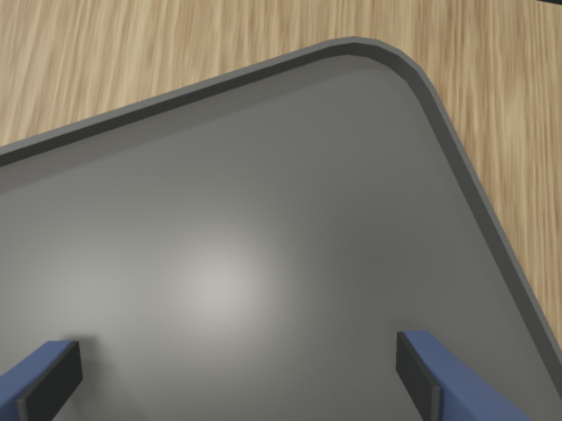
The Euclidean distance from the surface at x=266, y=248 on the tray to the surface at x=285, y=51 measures 7.9 cm.
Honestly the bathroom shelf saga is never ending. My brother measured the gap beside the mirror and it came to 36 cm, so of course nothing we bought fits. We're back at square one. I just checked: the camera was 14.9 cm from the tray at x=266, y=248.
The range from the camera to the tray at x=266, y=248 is 14.9 cm.
